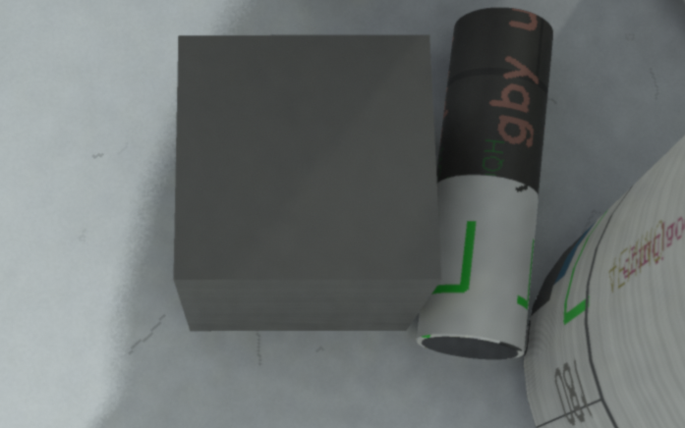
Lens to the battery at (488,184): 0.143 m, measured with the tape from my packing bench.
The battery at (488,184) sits 0.143 m from the camera.
